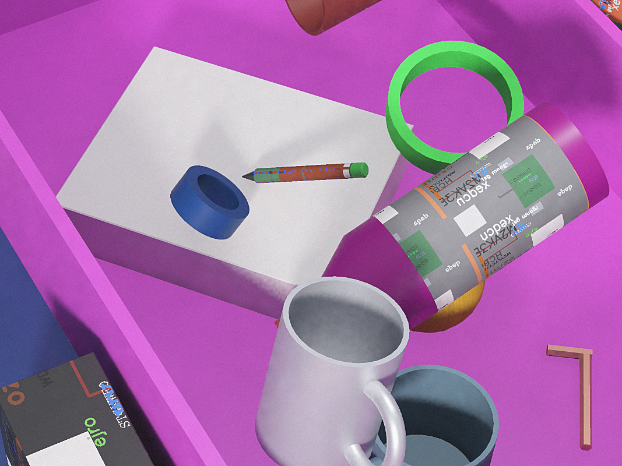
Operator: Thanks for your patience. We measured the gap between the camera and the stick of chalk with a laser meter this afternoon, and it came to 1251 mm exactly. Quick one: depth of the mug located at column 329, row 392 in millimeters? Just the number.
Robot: 806
